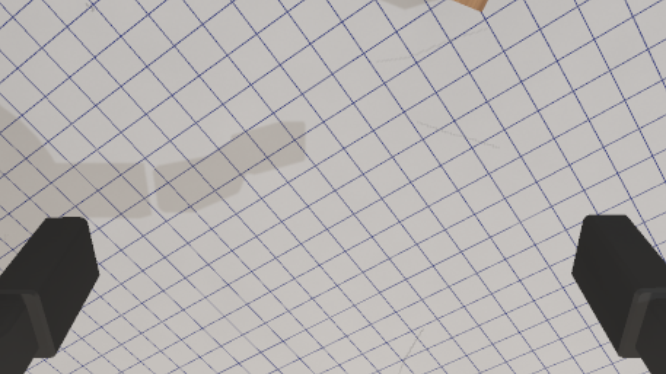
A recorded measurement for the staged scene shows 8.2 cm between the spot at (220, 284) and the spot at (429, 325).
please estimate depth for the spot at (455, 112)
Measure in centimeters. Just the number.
19.5
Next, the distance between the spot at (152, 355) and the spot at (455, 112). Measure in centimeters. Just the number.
15.8
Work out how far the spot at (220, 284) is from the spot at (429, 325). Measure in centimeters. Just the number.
8.2
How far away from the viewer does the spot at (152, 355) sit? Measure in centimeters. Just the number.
25.4
